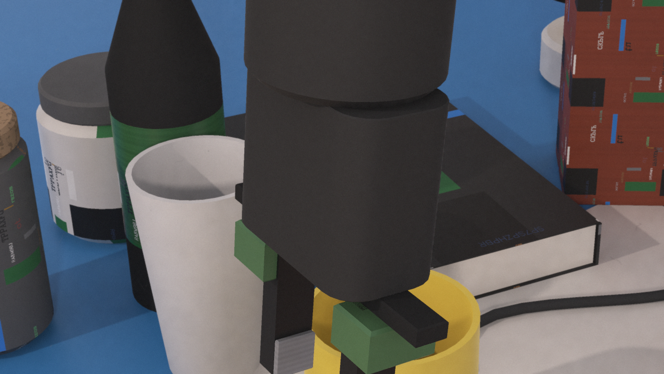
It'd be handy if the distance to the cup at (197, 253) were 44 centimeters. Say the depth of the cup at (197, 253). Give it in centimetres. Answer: 59.8
